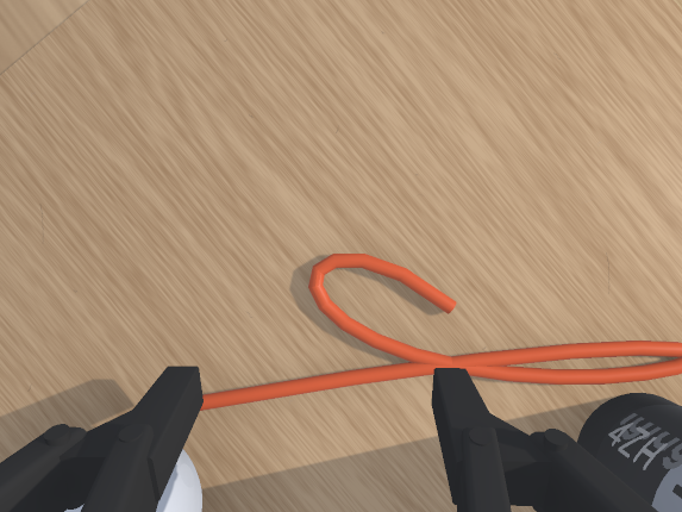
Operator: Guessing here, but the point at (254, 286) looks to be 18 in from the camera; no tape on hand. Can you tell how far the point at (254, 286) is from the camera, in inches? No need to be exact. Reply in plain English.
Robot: The distance from the camera to the point at (254, 286) is 8 in.
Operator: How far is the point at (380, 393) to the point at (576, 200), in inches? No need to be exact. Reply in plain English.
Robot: A string stretched from the point at (380, 393) to the point at (576, 200) would measure 4 in.
